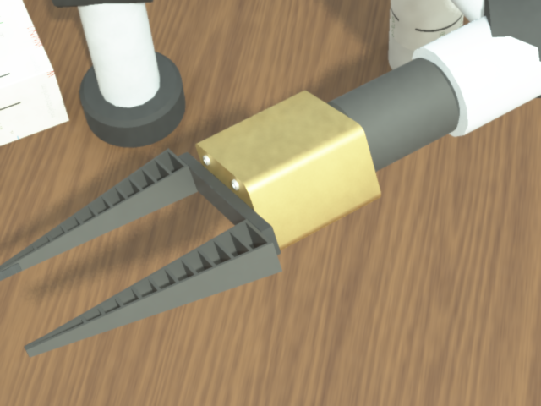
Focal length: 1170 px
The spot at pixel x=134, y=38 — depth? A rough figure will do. approx. 89 centimeters
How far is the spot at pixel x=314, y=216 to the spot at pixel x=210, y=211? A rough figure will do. approx. 39 centimeters
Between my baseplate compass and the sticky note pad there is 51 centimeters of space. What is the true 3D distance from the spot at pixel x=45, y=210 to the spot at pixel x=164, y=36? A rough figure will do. approx. 20 centimeters
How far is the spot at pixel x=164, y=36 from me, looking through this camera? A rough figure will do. approx. 104 centimeters
